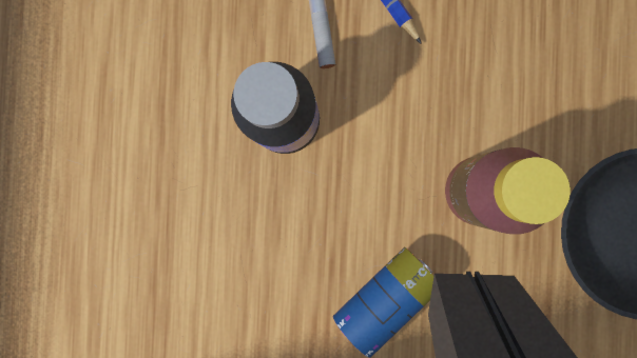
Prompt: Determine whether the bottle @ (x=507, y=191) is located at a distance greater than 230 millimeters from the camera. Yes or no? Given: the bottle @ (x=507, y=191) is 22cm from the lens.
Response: no

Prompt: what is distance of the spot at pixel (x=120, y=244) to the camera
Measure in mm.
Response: approximately 315 millimeters

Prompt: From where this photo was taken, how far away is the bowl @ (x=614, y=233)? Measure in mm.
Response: approximately 300 millimeters

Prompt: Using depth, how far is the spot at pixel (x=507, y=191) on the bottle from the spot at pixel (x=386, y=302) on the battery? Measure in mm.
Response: approximately 93 millimeters

